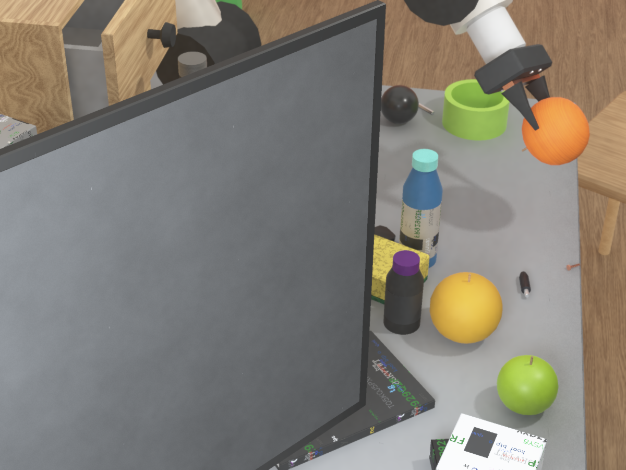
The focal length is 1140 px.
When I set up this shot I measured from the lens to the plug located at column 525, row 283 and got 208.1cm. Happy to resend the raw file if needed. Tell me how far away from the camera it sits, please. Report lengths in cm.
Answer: 208.1 cm
